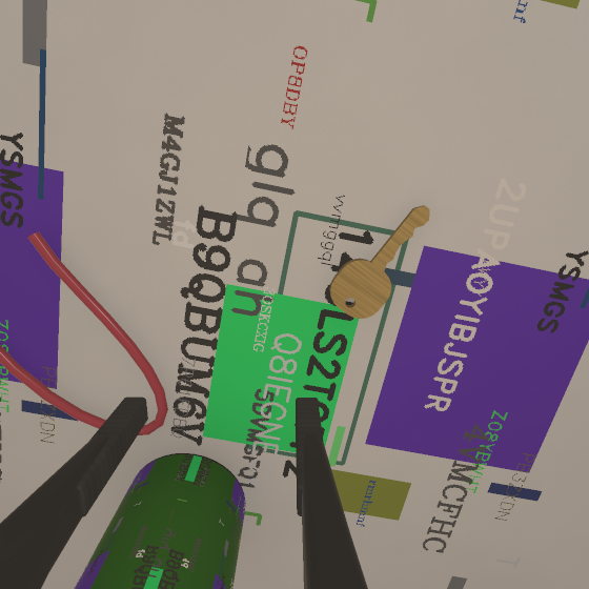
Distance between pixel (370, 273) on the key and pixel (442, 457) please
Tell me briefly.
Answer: Around 9.4 centimetres, point to point.
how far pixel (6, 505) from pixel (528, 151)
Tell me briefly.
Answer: 27.2 centimetres
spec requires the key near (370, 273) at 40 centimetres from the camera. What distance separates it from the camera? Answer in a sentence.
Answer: It's about 14.8 centimetres away.
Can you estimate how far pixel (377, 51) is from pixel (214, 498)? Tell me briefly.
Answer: About 17.5 centimetres.
